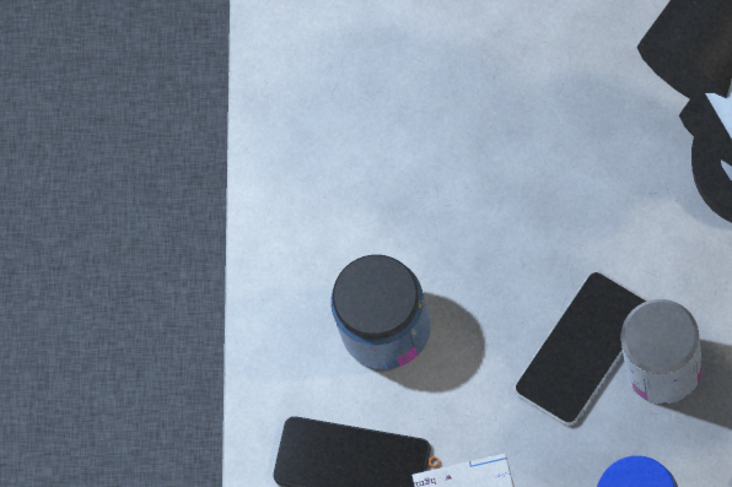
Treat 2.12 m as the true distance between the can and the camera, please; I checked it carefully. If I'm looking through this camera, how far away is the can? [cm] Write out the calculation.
Distance from the camera = 212.0 cm (as stated)
There's nothing to calculate: the depth is 212.0 cm.
